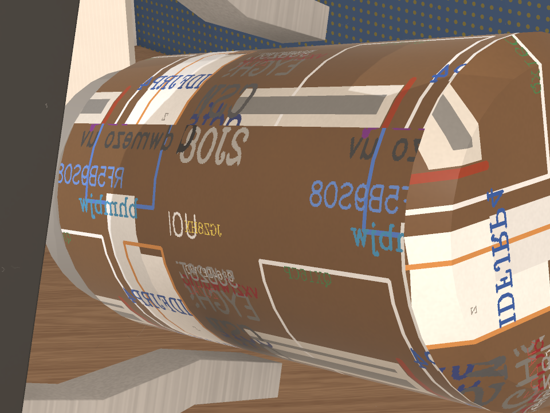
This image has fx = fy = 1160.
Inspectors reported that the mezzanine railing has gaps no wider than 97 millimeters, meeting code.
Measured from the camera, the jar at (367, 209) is 220 millimeters away.
